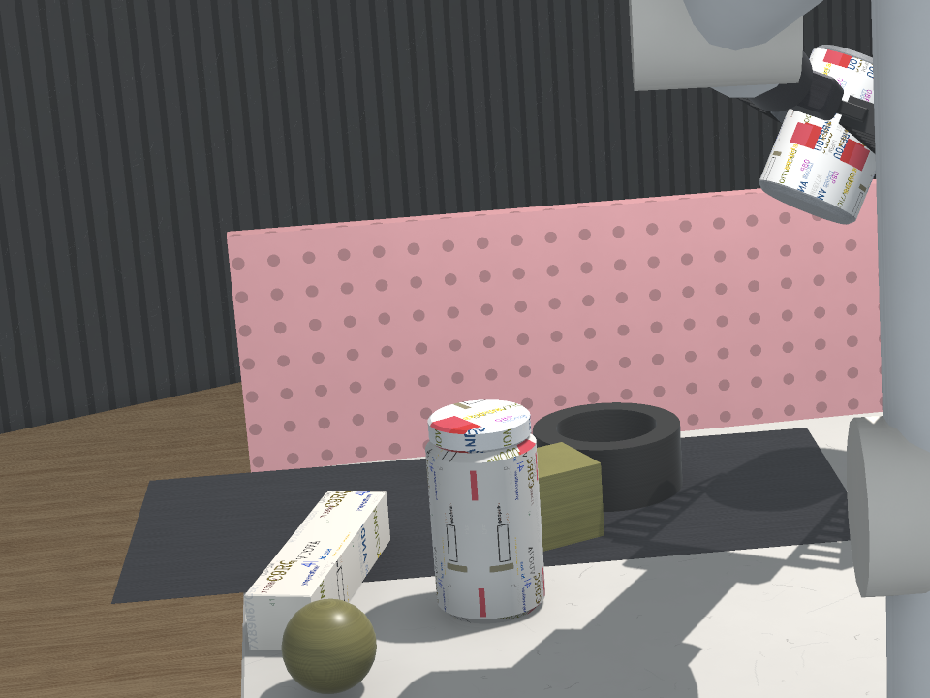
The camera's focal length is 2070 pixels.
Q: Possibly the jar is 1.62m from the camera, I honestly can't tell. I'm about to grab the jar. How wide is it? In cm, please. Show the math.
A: Depth ~ 132.4 cm
Edge pixels: (430, 515), (539, 508)
Apparent span = sqrt((539 - 430)**2 + (515 - 508)**2) = 109 px
Actual span = depth * apparent span / focal length = 132.4 * 109 / 2070 = 7.0 cm
